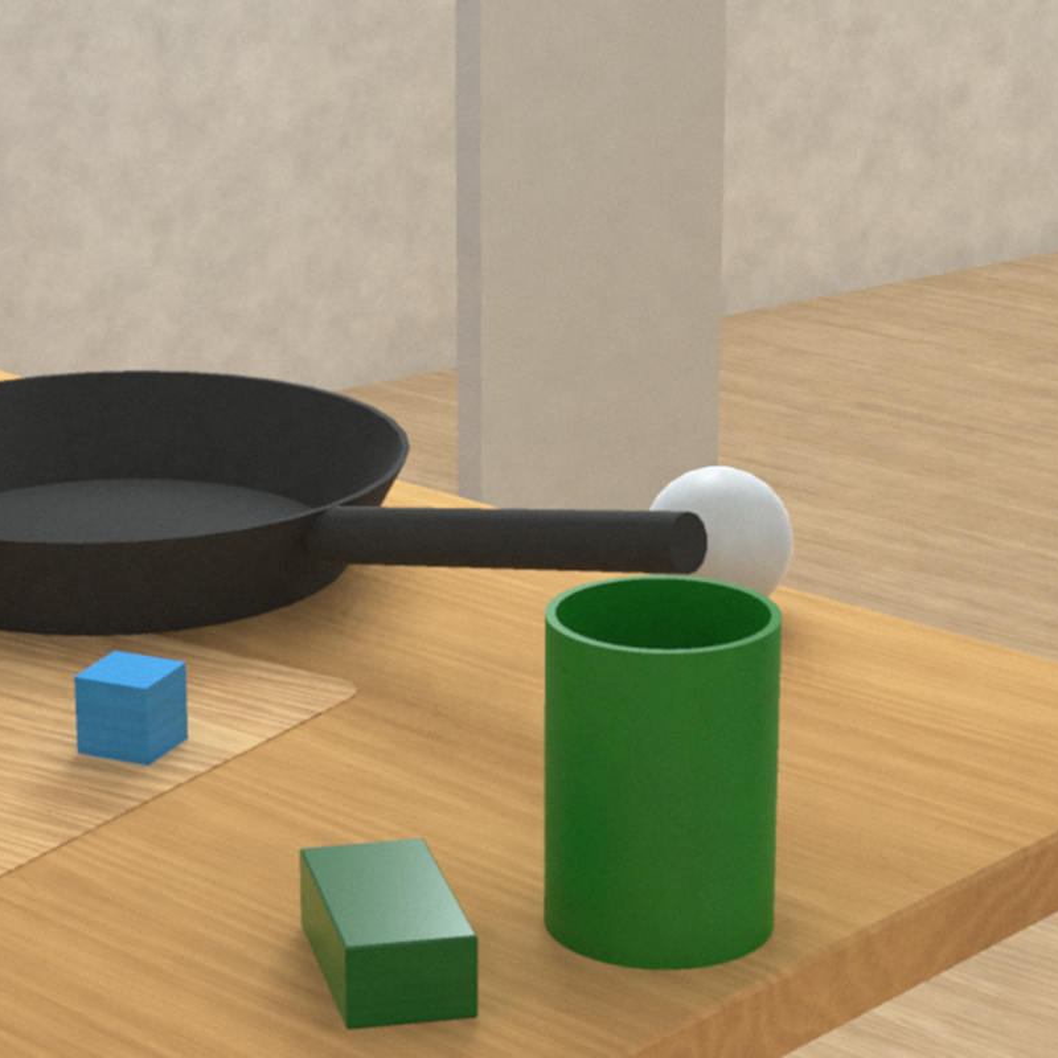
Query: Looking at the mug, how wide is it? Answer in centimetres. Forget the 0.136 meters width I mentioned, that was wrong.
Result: about 6.8 cm
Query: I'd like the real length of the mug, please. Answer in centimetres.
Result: about 12 cm
